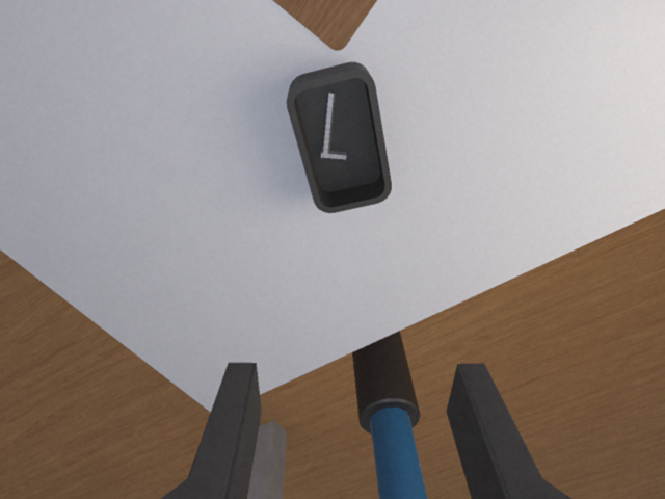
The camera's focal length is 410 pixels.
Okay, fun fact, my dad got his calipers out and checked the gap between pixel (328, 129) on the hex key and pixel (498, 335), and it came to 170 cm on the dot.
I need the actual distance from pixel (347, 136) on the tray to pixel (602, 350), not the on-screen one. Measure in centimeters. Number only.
205
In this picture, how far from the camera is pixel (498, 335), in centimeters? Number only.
188.6
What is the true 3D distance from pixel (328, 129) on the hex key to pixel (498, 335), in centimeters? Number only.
170
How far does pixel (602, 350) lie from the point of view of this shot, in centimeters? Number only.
196.8
